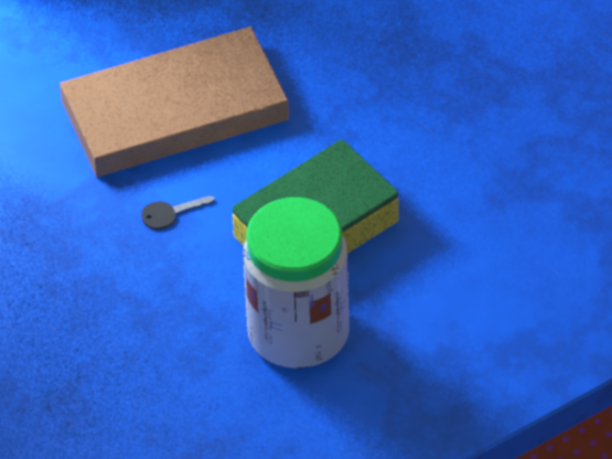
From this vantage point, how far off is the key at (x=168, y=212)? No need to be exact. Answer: 11 ft
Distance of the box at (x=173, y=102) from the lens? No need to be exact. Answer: 11 ft
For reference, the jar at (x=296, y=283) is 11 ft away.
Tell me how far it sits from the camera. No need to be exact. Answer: 11 ft
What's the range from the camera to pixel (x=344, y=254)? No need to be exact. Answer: 11 ft
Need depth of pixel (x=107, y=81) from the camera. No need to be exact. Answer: 12 ft
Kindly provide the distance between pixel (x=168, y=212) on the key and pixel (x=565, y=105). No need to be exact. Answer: 1 ft
